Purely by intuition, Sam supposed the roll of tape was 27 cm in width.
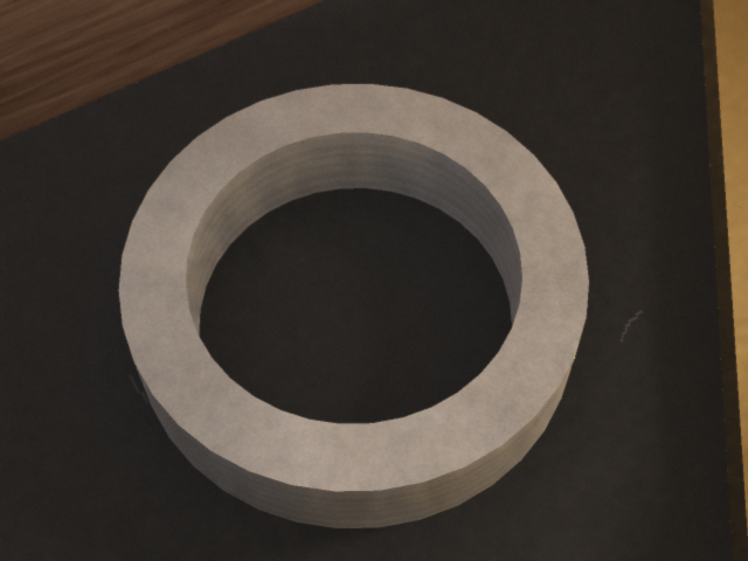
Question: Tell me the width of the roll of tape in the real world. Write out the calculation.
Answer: Distance ≈ 26.9 cm
Endpoints: (129, 230), (567, 376)
Size in pixels = sqrt((567 - 129)^2 + (376 - 230)^2) = 462 px
Focal length ≈ 1210 px
Real size = distance * size in pixels / focal length = 26.9 * 462 / 1210 = 10.3 cm
